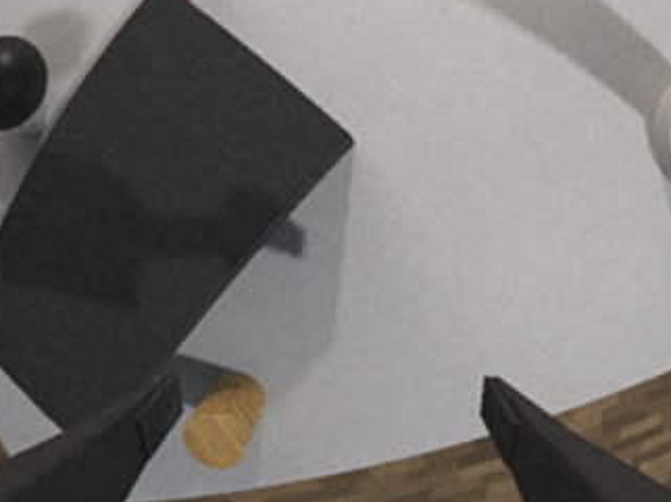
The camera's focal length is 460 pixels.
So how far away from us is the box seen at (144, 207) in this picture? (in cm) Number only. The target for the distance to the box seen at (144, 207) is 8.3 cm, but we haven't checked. 21.8
